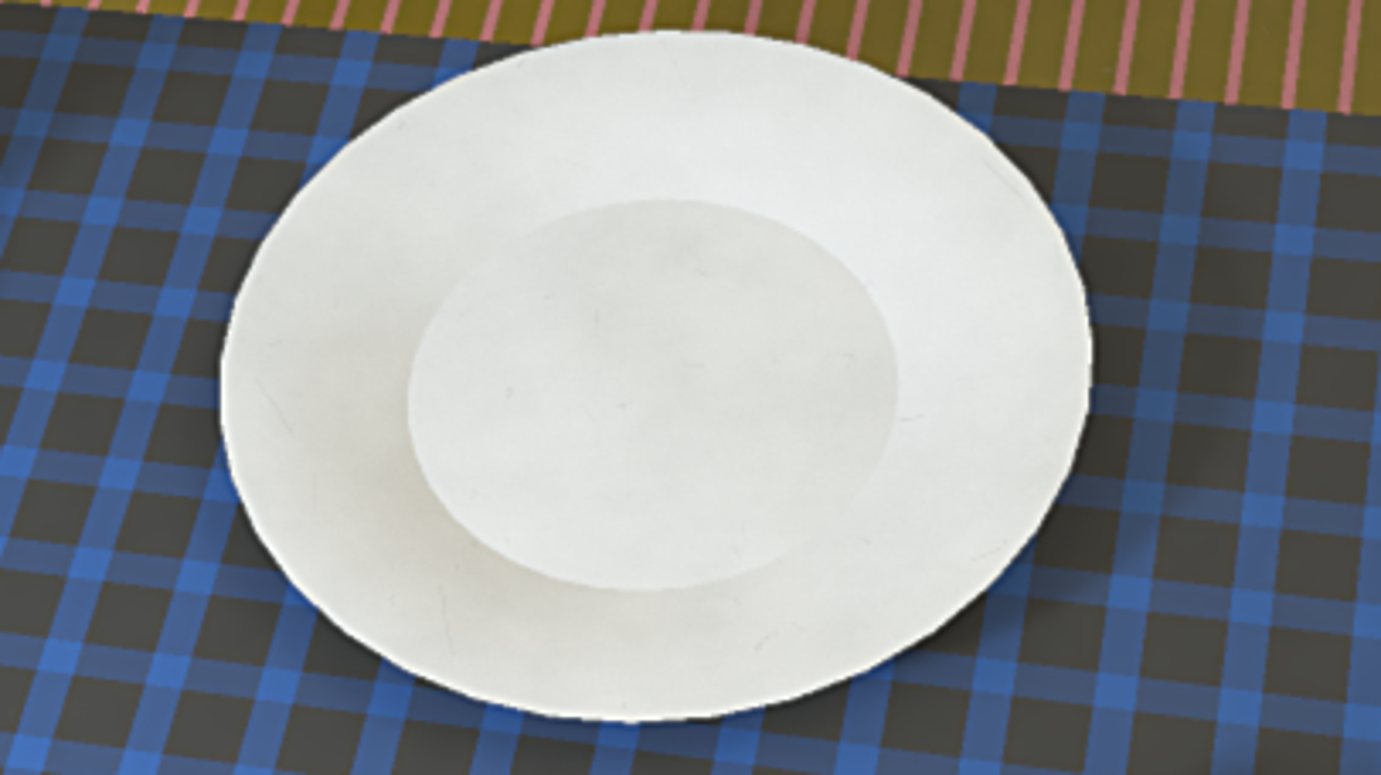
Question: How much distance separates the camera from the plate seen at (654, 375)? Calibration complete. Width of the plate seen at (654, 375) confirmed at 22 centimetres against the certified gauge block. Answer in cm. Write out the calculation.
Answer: Physical size ≈ 22.0 cm (as stated)
Edges: (222, 375), (1090, 375)
Size in pixels = 1090 - 222 = 868 px
Focal length ≈ 3210 px
Distance from the camera = focal length * physical size / size in pixels = 3210 * 22.0 / 868 = 81.4 cm
